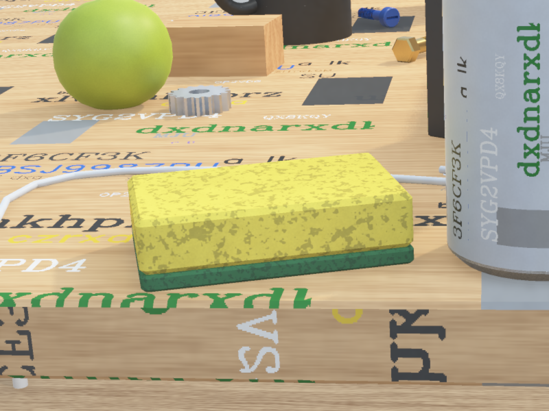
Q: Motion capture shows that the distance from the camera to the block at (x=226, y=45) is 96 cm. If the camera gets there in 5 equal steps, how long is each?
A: 19.2 cm
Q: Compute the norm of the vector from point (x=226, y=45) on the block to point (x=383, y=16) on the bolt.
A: 23.3 cm
